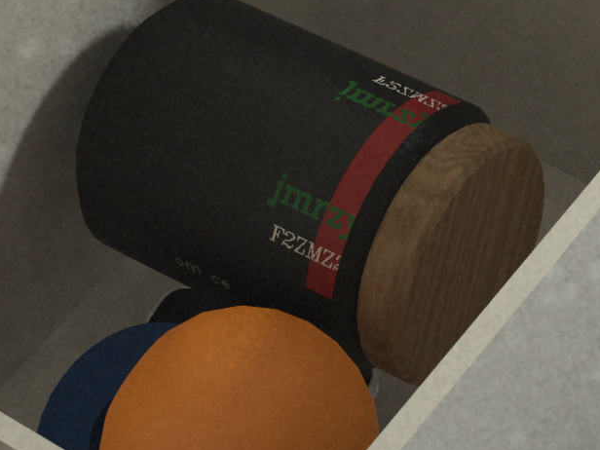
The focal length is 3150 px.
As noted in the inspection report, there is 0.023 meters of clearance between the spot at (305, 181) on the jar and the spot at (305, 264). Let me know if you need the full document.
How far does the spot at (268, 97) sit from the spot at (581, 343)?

I get 0.148 meters.

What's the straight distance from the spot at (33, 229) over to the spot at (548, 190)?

I get 0.181 meters.

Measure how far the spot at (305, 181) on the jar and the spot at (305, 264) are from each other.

Straight line: 0.023 meters.

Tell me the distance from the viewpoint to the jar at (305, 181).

The depth is 0.875 meters.

